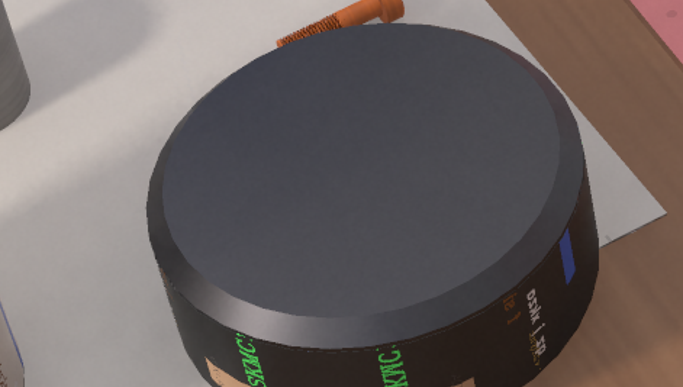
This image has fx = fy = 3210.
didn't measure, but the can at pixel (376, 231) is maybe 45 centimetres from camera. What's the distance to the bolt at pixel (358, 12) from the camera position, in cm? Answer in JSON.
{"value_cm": 68.3}
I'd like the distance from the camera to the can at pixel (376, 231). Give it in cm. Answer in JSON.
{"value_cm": 60}
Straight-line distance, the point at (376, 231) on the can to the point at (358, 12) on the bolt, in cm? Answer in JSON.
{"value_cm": 9.5}
